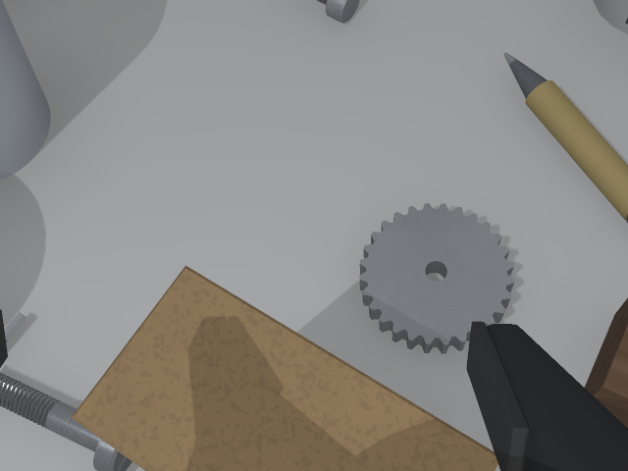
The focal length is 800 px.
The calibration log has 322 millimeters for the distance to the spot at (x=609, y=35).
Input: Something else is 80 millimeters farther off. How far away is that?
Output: 402 millimeters
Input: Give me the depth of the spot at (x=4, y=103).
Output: 283 millimeters
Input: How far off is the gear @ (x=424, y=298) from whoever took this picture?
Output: 269 millimeters
